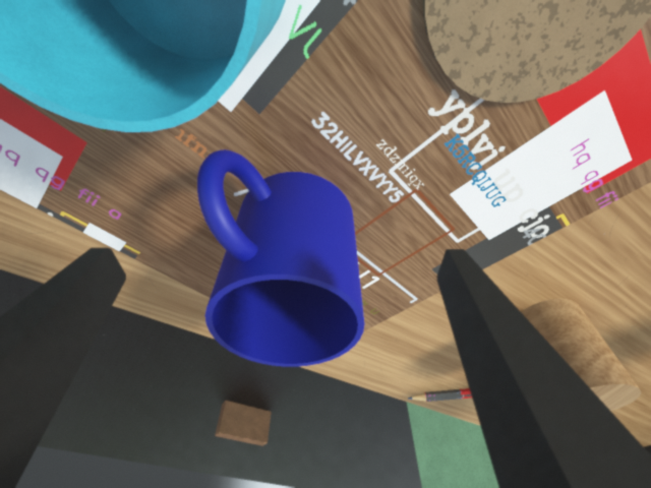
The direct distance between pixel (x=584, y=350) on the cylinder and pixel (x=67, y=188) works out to 356 mm.
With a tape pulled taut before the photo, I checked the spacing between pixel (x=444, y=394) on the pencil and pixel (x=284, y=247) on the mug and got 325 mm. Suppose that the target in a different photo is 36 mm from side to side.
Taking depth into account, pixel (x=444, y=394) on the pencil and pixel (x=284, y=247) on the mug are 325 mm apart.
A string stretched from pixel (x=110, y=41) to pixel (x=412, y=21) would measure 120 mm.
